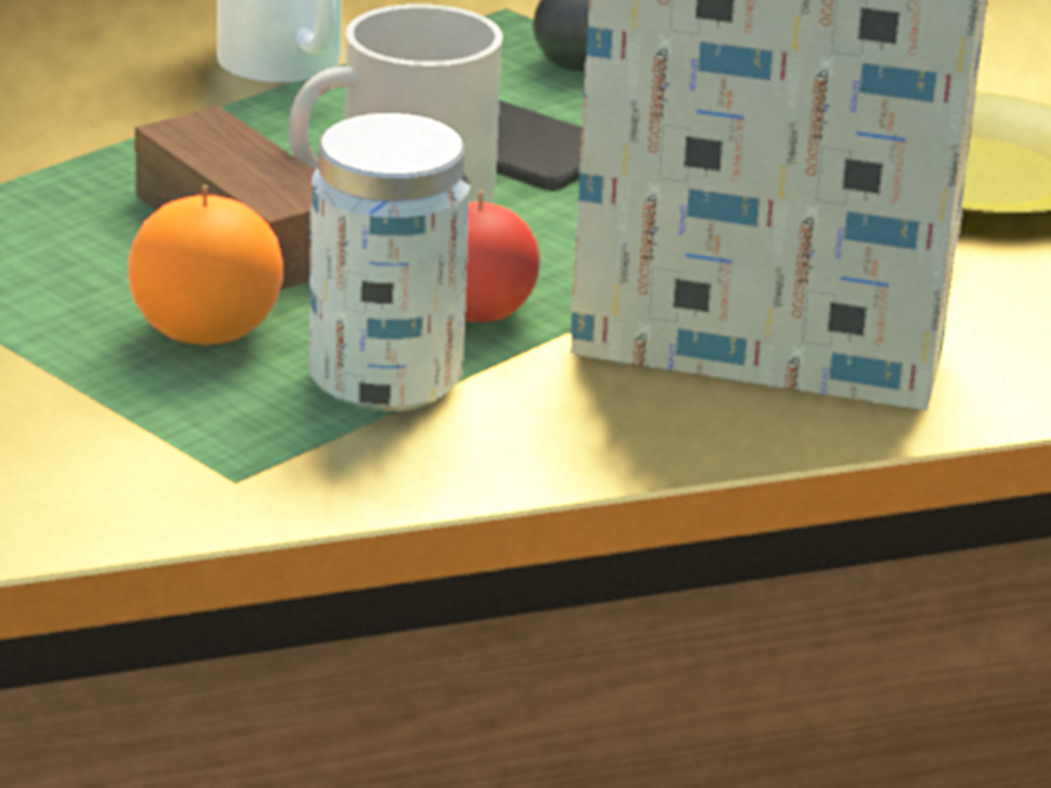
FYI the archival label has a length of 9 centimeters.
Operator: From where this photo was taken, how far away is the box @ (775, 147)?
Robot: The distance between the lens and the box @ (775, 147) is 135 centimeters.
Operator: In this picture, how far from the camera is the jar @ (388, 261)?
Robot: In camera coordinates, the jar @ (388, 261) has a depth of 133 centimeters.
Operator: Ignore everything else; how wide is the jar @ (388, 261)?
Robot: The width across the jar @ (388, 261) works out to 7 centimeters.
